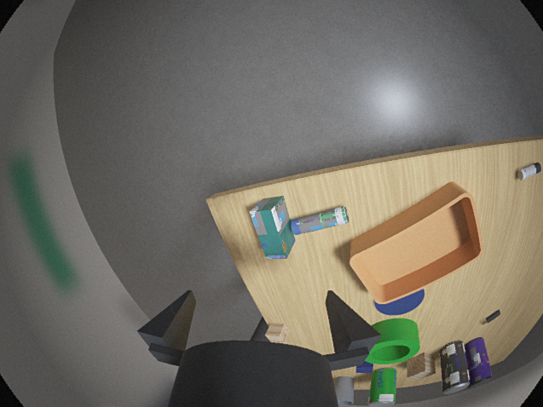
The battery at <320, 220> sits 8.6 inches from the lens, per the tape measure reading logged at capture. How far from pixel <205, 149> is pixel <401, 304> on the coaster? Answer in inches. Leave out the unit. 41.9
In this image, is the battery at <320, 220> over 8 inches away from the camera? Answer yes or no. Yes.
